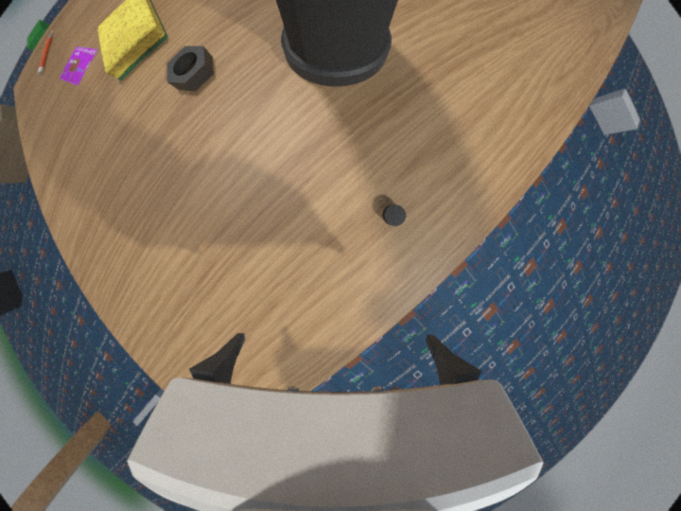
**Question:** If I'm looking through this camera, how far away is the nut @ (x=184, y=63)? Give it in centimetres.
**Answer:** 15.9

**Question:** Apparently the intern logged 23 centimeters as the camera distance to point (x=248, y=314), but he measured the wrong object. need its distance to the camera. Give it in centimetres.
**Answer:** 20.9

